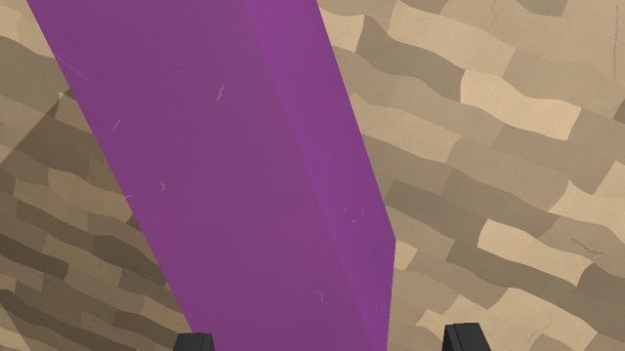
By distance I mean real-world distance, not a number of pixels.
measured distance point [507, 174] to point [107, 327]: 23 centimeters
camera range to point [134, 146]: 12.7 centimeters
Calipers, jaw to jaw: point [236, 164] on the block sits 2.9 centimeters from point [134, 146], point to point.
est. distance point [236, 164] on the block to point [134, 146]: 2.9 centimeters
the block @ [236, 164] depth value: 12.3 centimeters
